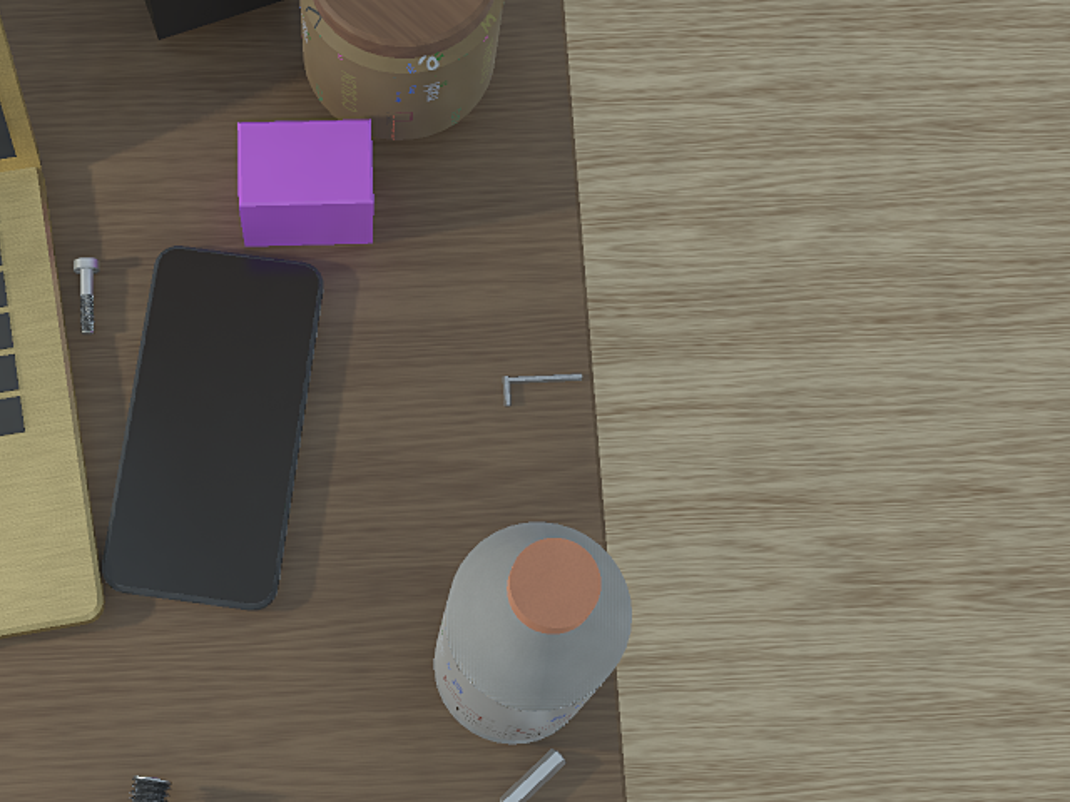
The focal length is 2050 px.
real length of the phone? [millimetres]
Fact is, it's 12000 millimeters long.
12000 millimeters can't be right. It looks like about 154 millimeters.

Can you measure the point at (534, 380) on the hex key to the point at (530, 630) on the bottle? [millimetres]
216 millimeters

